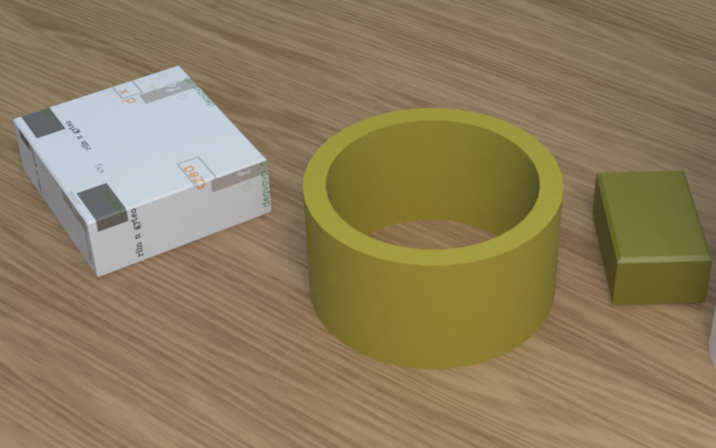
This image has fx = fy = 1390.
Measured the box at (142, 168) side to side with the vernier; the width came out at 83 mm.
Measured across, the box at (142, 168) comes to 83 mm.
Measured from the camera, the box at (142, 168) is 540 mm away.
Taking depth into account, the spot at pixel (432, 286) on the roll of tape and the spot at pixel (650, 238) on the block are 93 mm apart.
